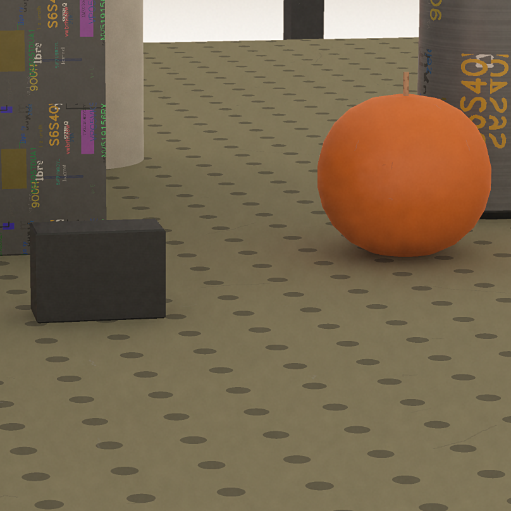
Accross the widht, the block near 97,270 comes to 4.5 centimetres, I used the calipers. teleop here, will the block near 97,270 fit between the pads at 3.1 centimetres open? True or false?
false

